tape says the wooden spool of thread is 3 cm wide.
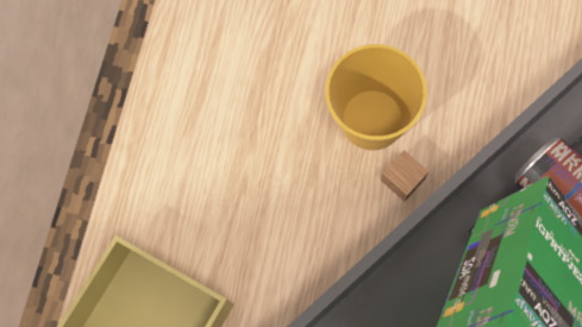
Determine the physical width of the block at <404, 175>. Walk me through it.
Distance from the camera ≈ 69.7 cm
Edge pixels: (391, 164), (417, 187)
Size in pixels = √((417 − 391)² + (187 − 164)²) = 35 px
Focal length ≈ 810 px
Real size = distance from the camera × size in pixels ÷ focal length = 69.7 × 35 ÷ 810 = 3.0 cm
